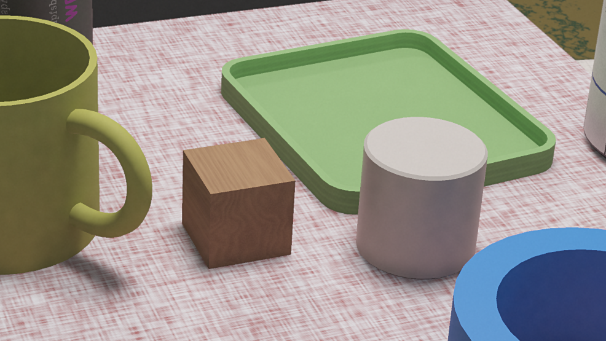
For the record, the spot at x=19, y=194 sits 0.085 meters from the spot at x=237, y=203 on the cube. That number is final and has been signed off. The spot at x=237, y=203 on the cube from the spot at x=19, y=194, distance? 0.085 meters
